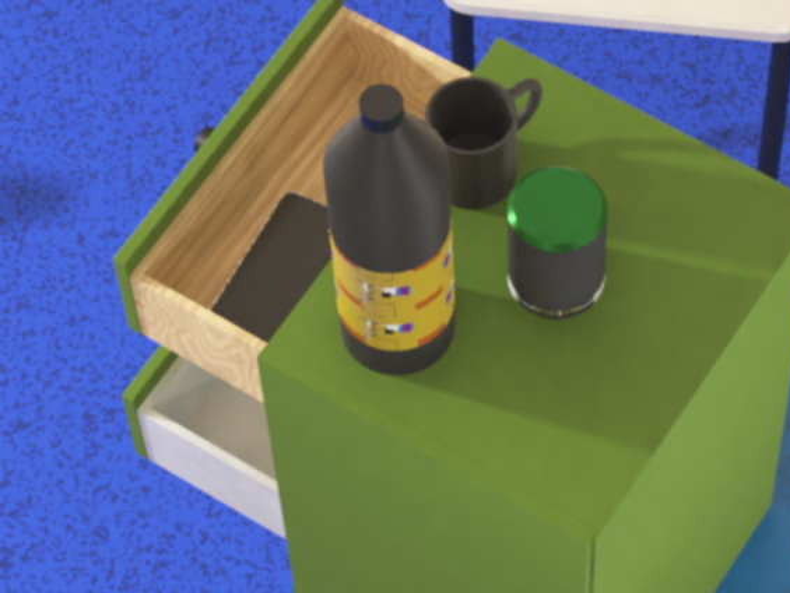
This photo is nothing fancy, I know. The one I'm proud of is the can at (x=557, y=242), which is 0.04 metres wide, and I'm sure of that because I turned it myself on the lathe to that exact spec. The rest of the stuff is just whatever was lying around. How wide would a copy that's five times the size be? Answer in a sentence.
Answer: It works out to 0.2 metres.
